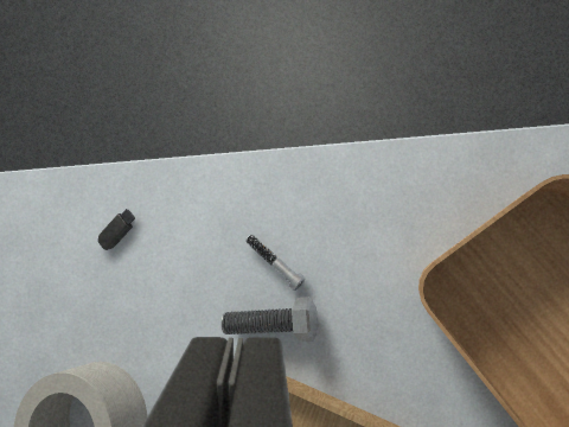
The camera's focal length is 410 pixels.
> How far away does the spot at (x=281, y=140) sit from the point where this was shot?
approx. 1070 mm
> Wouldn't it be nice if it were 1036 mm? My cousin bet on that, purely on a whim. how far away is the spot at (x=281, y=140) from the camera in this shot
approx. 1070 mm
